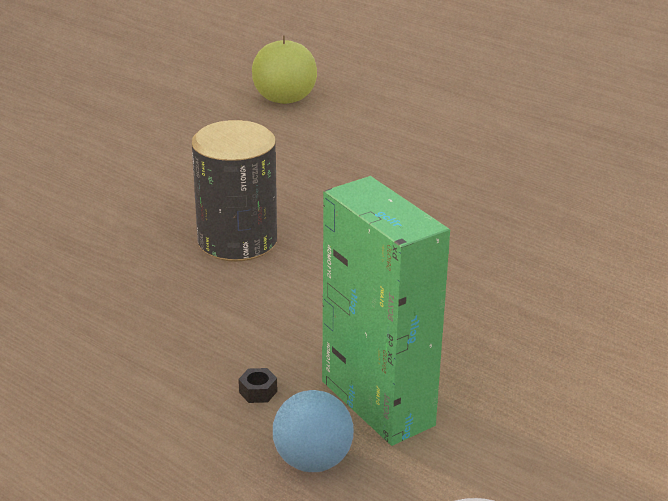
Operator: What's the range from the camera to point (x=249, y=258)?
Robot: approximately 1039 mm
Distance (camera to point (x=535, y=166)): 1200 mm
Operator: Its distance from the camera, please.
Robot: 1200 mm
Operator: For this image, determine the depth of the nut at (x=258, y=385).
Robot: approximately 884 mm
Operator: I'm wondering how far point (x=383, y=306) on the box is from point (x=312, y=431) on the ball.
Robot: approximately 96 mm
